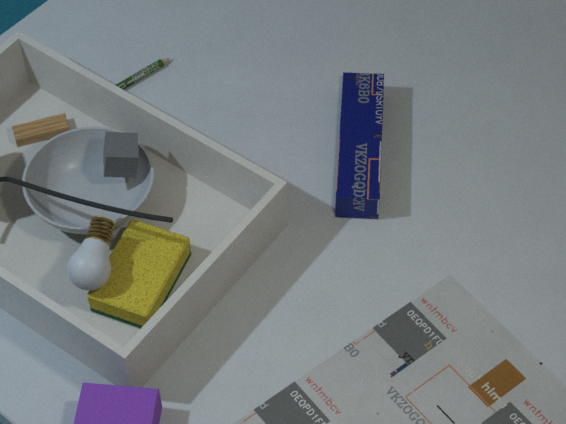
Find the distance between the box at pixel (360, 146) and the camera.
4.8 ft

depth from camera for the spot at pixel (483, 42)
5.3 ft

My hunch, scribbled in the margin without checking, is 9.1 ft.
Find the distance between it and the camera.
5.3 ft

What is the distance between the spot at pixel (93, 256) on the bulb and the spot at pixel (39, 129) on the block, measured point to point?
0.8 ft

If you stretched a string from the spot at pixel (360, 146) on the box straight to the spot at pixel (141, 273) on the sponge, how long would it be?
0.9 ft

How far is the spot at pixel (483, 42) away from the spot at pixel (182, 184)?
1.4 ft

